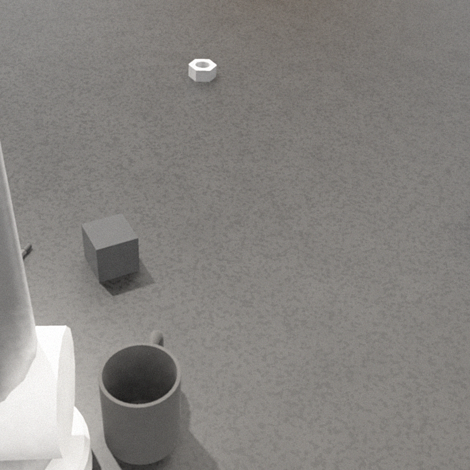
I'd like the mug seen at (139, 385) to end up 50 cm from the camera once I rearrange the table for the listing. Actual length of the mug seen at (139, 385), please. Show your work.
Distance from the camera: about 58.1 cm
Opposite edges: (135, 342), (148, 463)
Size in the image = sqrt((148 - 135)^2 + (463 - 342)^2) = 122 px
Focal length: about 690 px
True size = distance from the camera * size in the image / focal length = 58.1 * 122 / 690 = 10.3 cm
